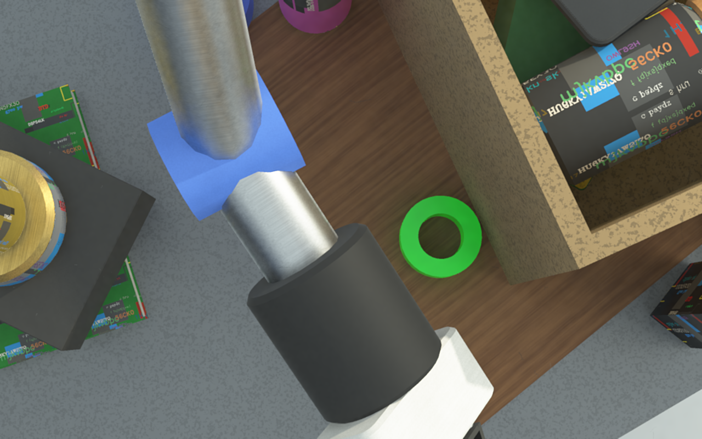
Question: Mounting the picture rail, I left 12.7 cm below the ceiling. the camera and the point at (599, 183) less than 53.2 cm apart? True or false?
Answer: false

